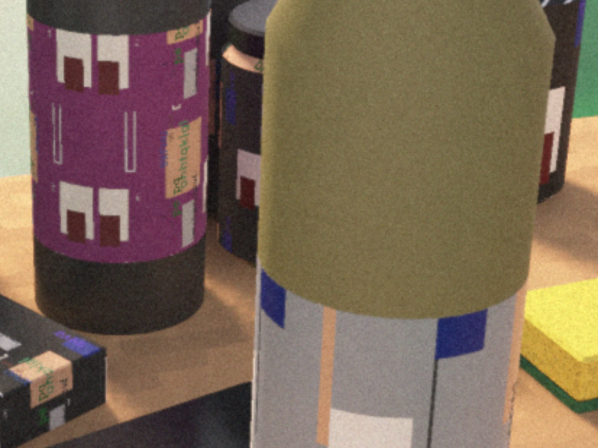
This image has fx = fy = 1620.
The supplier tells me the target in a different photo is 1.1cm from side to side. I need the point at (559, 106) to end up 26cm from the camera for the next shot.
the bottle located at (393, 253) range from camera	48cm
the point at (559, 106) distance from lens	93cm
